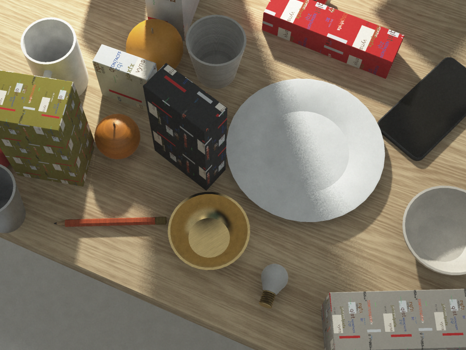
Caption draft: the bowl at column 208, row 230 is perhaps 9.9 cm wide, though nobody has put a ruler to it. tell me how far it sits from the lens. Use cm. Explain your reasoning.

Real span ≈ 10.1 cm
Opposite edges: (168, 230), (249, 230)
Span in pixels = 249 − 168 = 81 px
Focal length ≈ 720 px
Distance = focal length × real span / span in pixels = 720 × 10.1 / 81 = 89.8 cm
